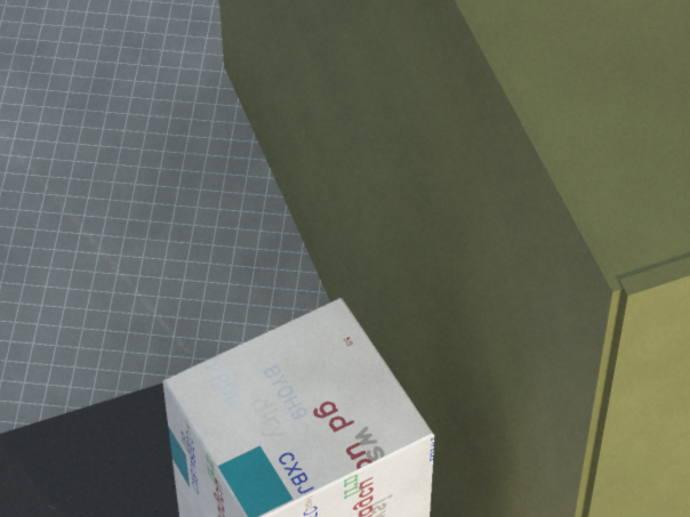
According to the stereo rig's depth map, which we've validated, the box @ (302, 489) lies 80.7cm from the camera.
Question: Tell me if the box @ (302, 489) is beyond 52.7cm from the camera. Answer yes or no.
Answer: Yes

